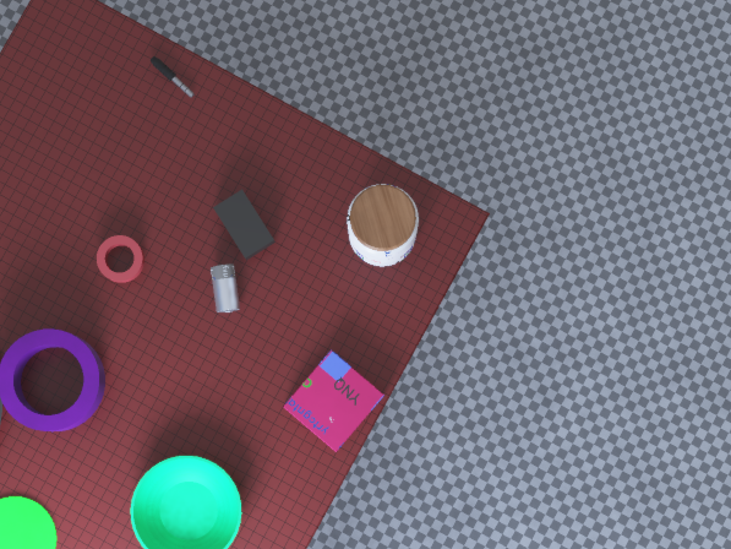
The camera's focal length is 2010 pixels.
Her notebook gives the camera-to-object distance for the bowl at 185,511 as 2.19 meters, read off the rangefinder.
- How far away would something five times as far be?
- 10.95 meters
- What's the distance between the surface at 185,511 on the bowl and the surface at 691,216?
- 0.98 meters
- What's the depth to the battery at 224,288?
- 2.19 meters
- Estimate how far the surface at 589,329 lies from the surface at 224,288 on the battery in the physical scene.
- 0.79 meters
